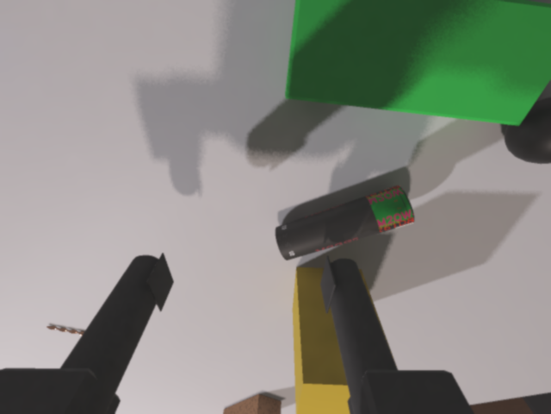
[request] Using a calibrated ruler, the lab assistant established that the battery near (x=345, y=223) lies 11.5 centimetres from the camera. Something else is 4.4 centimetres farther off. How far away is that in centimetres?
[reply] 15.9 centimetres
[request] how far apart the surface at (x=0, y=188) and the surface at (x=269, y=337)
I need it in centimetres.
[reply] Roughly 22.4 centimetres
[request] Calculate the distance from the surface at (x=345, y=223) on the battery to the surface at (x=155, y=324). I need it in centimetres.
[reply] Roughly 20.4 centimetres
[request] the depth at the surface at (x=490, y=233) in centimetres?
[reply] Roughly 13.9 centimetres
